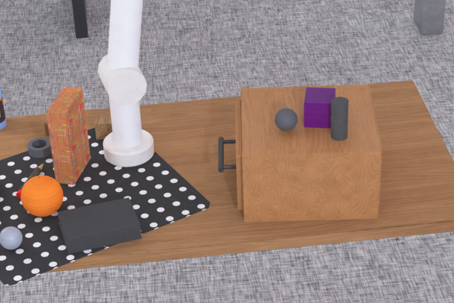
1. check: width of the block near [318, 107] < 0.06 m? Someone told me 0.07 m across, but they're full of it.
Yes.
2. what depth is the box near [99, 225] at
2.22 m.
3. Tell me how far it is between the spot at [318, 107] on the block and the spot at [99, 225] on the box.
0.46 m.
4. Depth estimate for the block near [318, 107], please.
2.22 m.
